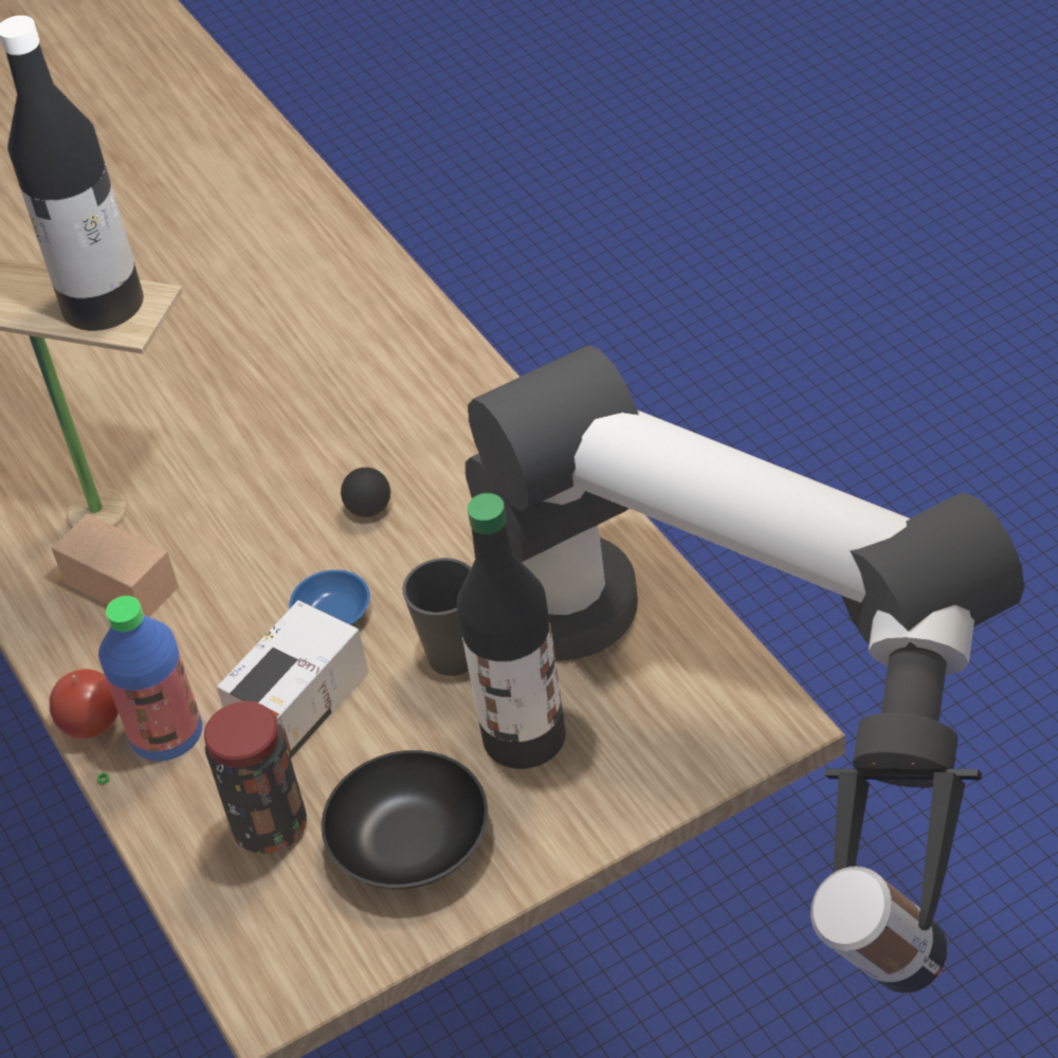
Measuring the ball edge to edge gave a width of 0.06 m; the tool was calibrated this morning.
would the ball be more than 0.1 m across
No.
